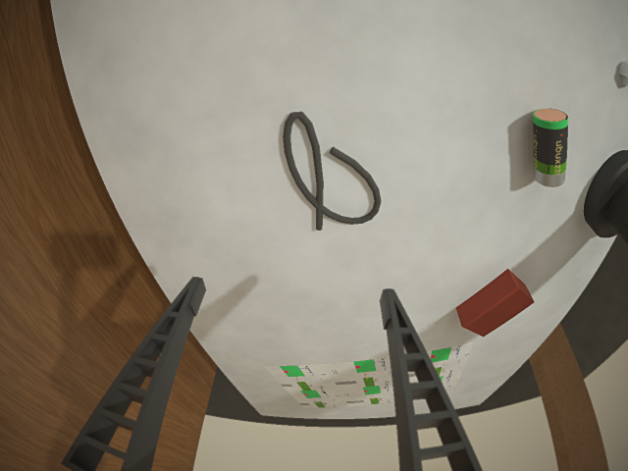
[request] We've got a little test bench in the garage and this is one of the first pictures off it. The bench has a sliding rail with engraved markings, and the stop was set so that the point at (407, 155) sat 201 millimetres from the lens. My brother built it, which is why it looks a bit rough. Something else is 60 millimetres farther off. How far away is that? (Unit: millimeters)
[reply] 261
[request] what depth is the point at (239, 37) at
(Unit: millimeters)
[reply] 153
